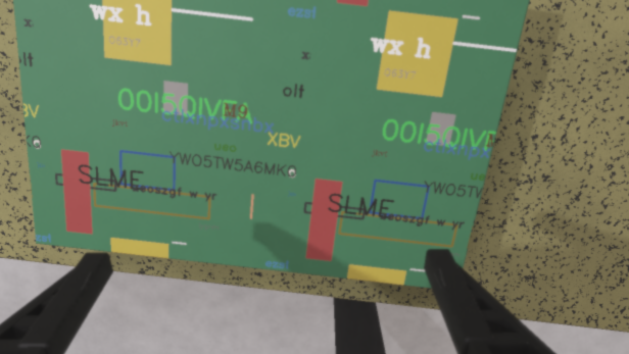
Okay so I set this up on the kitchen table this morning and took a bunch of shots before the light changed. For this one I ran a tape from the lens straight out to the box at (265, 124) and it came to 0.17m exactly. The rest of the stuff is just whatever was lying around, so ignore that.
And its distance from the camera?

0.17m

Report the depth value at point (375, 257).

0.187m

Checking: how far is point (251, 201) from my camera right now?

0.18m

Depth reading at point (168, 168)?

0.176m

